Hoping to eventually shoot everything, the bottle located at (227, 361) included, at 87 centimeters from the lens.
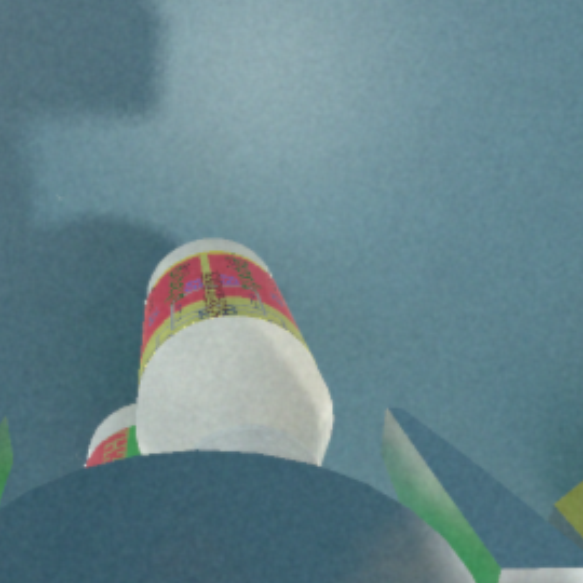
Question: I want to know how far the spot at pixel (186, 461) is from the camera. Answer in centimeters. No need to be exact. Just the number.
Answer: 6

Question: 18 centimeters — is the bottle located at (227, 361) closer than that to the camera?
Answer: yes

